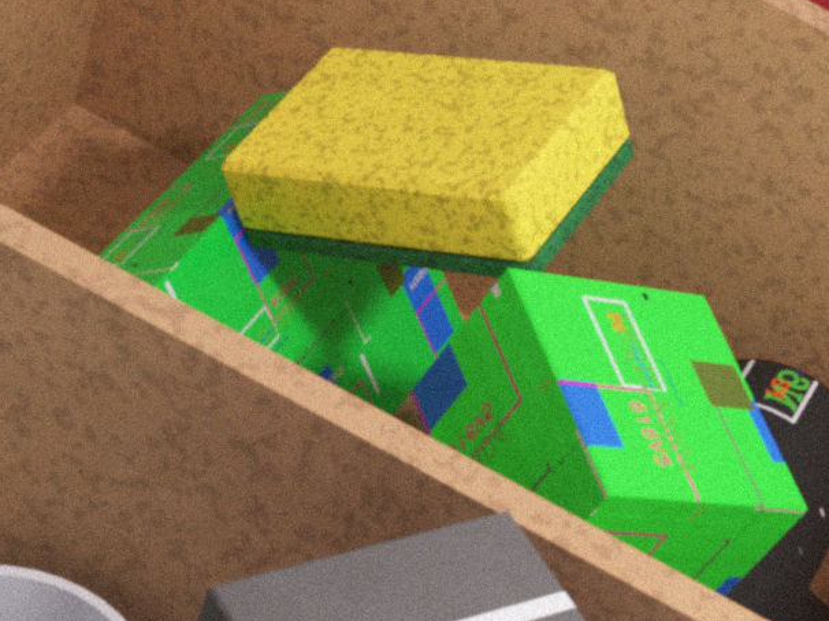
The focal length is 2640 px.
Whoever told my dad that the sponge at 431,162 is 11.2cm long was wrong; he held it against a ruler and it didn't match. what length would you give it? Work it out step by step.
Distance ≈ 75.5 cm
Edge pixels: (237, 148), (615, 178)
Apparent size = sqrt((615 - 237)^2 + (178 - 148)^2) = 379 px
Physical size = distance * apparent size / focal length = 75.5 * 379 / 2640 = 10.8 cm
